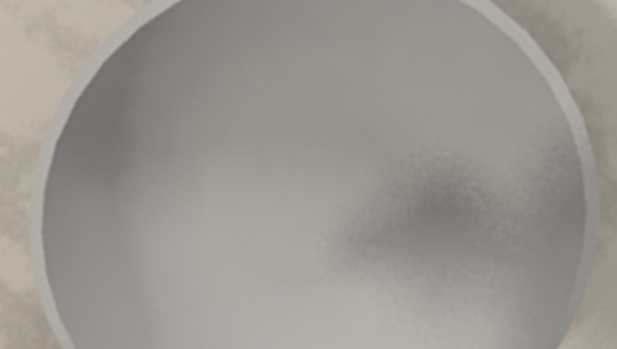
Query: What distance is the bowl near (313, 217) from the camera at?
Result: 259 mm
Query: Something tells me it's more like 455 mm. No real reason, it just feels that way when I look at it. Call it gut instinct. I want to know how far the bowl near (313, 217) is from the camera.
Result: 259 mm
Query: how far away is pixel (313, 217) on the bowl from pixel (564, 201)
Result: 66 mm
